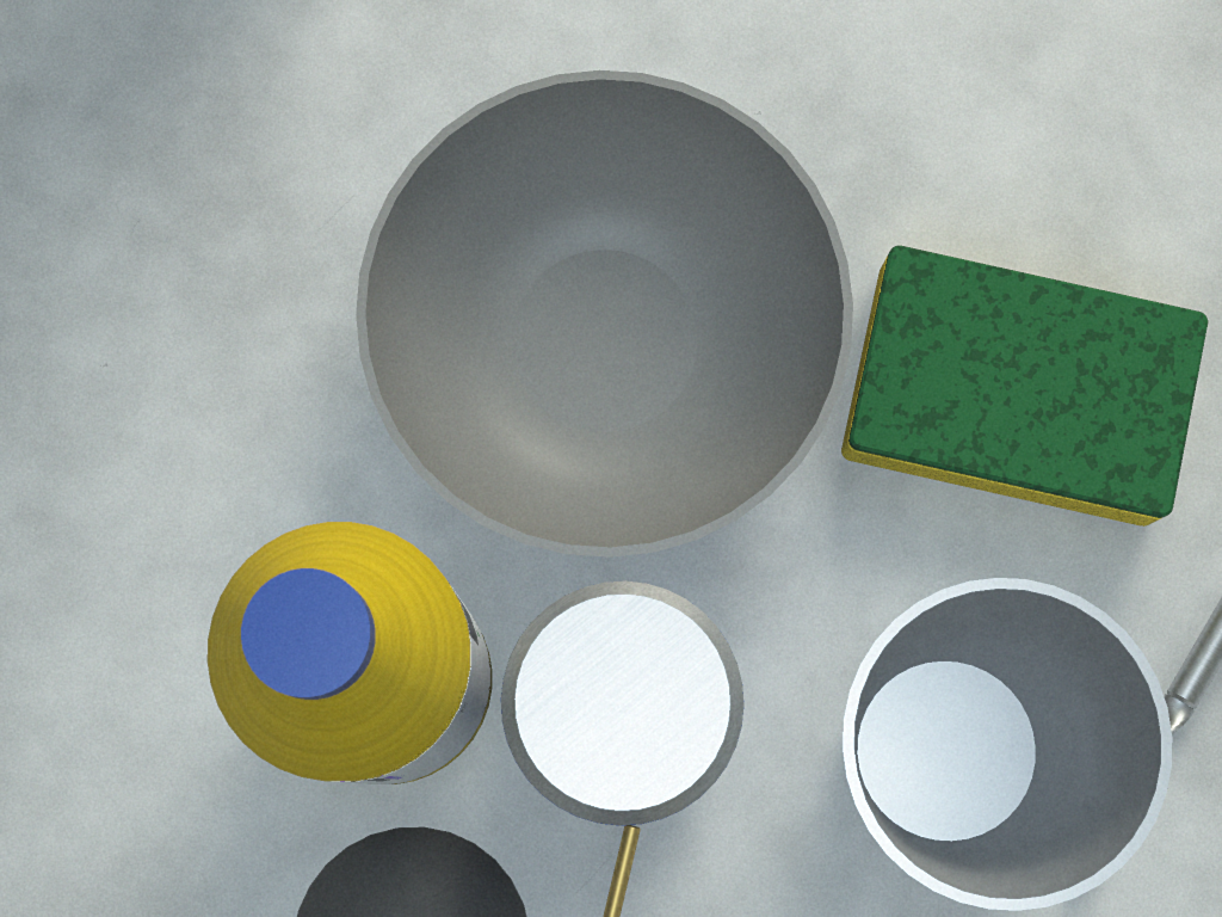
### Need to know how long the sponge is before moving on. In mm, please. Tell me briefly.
Probably 106 mm.

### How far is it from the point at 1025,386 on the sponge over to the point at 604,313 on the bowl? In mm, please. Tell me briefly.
About 139 mm.

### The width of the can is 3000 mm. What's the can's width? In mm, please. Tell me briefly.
It looks closer to 65 mm, so I'd double-check that 3000 mm.

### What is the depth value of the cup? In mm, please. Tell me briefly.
Close to 713 mm.

